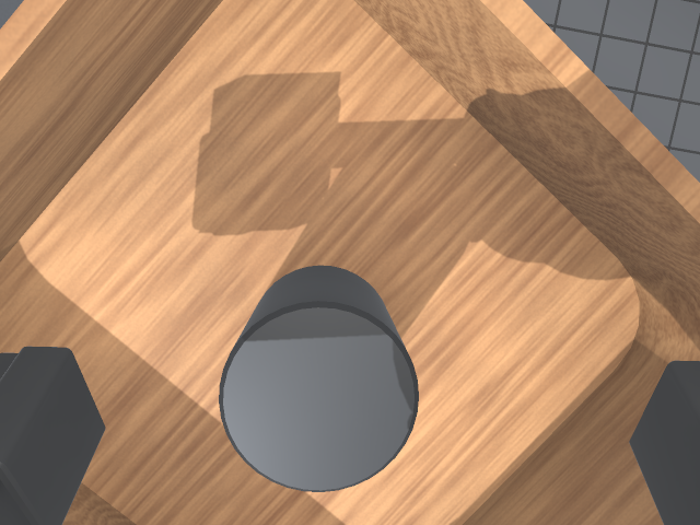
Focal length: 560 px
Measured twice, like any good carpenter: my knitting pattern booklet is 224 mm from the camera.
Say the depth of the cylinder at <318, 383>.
117 mm
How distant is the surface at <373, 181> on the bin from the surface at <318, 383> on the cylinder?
70 mm
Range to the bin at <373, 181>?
165 mm
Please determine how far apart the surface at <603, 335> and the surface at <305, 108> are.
115 mm
